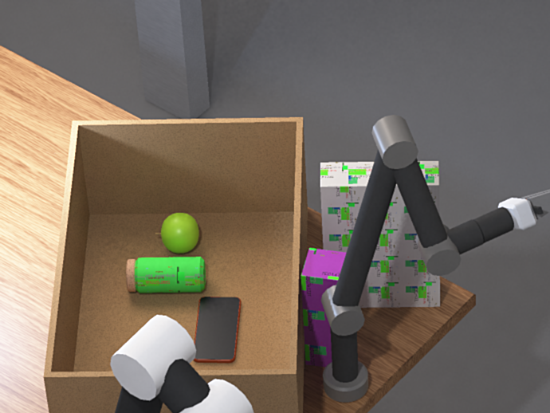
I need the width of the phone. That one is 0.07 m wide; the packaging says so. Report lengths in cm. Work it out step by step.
True size ≈ 7.0 cm, as given
So the width is 7.0 cm.
